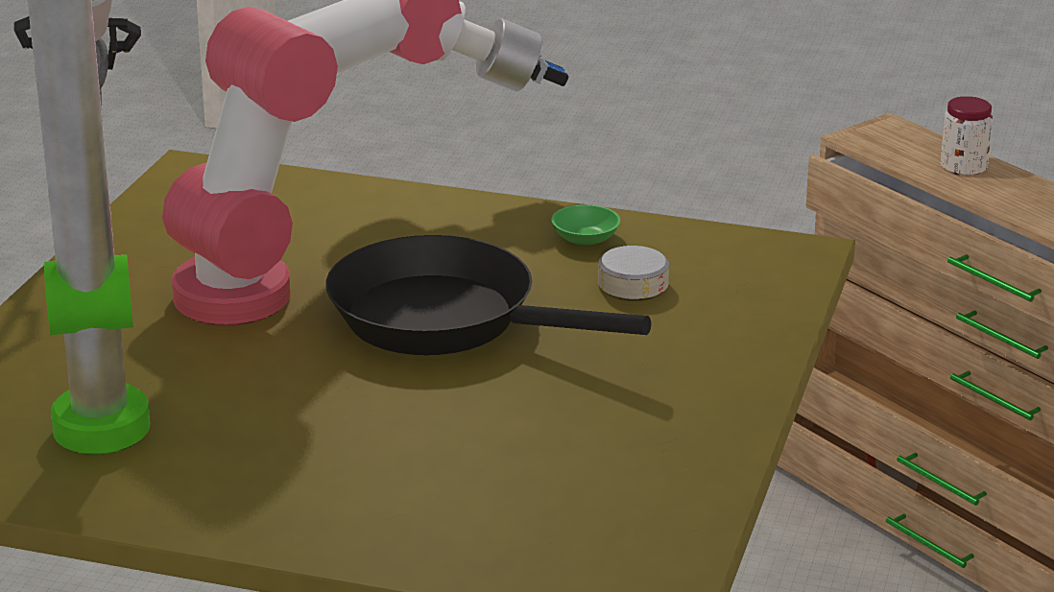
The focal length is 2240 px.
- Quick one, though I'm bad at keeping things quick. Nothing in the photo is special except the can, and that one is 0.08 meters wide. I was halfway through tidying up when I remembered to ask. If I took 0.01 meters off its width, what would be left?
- 0.07 meters
